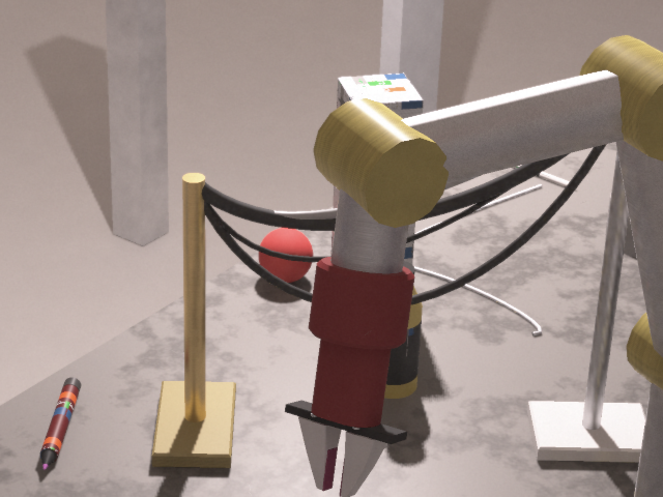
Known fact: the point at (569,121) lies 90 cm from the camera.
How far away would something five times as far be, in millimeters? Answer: 4500
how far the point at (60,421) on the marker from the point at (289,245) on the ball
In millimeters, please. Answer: 273
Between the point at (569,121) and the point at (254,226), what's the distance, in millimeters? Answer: 2173
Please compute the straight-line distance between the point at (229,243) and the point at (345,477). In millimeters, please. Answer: 273
